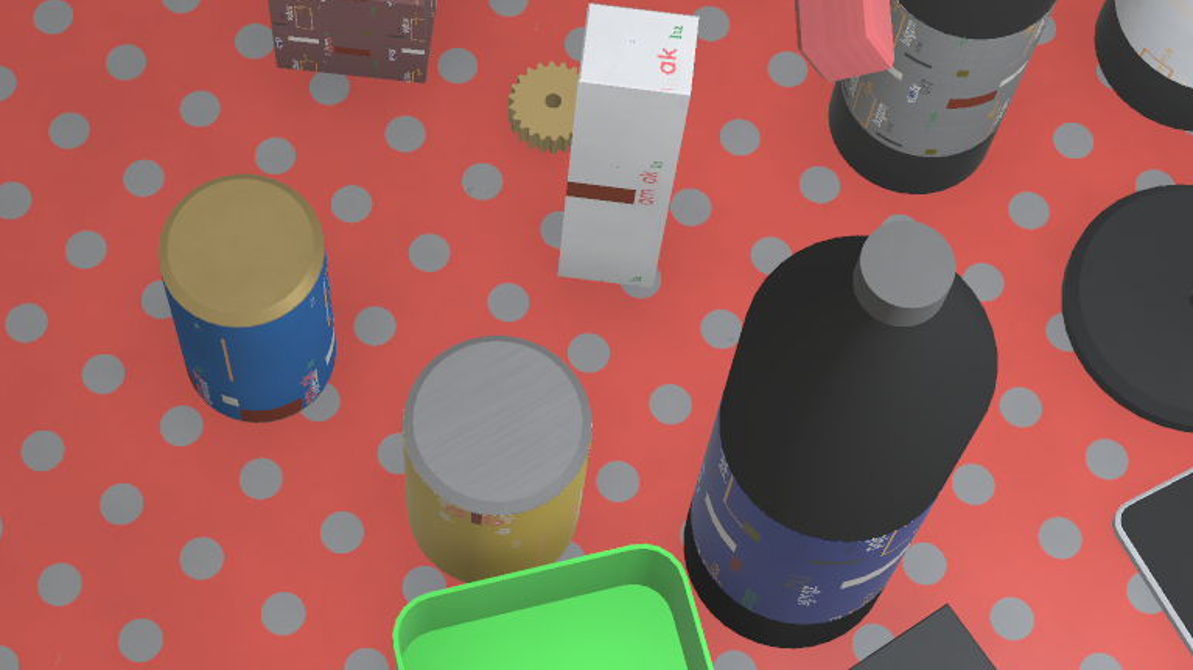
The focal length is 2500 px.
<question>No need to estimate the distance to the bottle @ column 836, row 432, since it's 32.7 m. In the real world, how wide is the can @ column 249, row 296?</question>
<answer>2.5 in</answer>
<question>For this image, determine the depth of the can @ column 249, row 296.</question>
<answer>38.6 in</answer>
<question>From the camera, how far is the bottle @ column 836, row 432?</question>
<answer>That 32.7 m doesn't fit this picture. I'd estimate 32.7 in.</answer>
